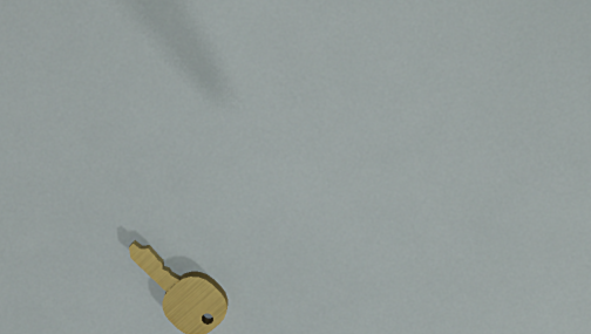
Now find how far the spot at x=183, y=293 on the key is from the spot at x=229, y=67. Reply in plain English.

That's roughly 7.6 cm.

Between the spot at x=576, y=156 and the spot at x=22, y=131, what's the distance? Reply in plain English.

17.1 cm or so.

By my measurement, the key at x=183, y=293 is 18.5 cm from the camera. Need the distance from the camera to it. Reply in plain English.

18.5 cm, going by the figure you gave.

